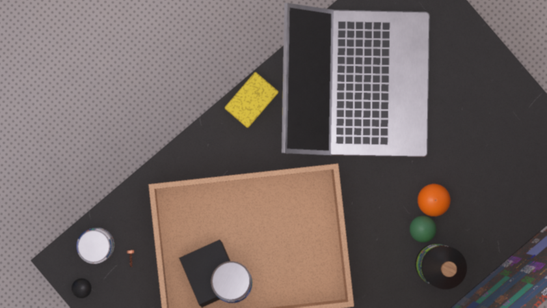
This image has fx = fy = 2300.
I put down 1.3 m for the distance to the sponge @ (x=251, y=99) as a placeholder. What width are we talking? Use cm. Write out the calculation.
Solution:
Distance from the camera ≈ 491.6 cm
Edge pixels: (239, 89), (263, 110)
Span in pixels = √((263 − 239)² + (110 − 89)²) = 32 px
Physical span = distance from the camera × span in pixels / focal length = 491.6 × 32 / 2300 = 6.8 cm
